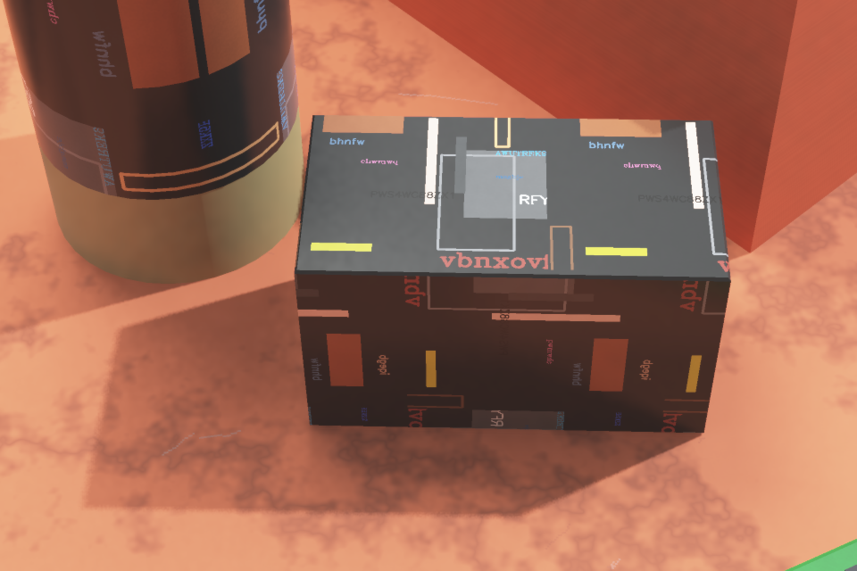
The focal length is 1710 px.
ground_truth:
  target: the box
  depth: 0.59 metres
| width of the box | 0.15 metres |
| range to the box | 0.59 metres |
